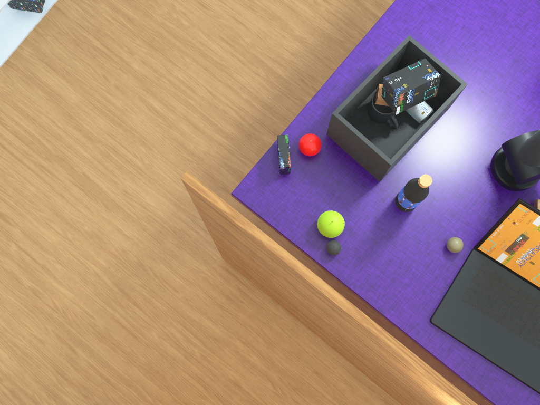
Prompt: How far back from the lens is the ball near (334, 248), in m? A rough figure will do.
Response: Approx. 1.7 m.

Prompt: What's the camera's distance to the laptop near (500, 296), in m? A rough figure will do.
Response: Approx. 1.7 m.

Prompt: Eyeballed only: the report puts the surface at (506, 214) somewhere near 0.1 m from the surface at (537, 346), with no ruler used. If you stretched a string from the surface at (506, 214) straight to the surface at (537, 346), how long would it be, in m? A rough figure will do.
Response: Approx. 0.4 m.

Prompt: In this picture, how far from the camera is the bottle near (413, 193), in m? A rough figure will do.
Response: Approx. 1.6 m.

